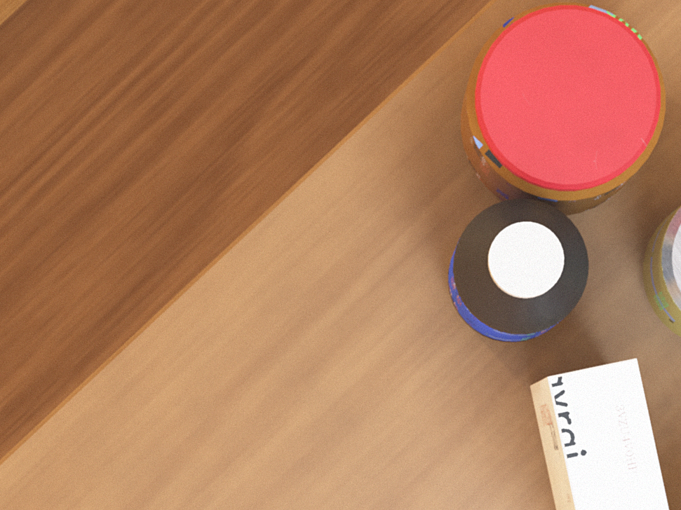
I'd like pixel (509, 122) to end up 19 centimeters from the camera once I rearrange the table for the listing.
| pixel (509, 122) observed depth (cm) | 167 |
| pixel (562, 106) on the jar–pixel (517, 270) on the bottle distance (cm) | 8 |
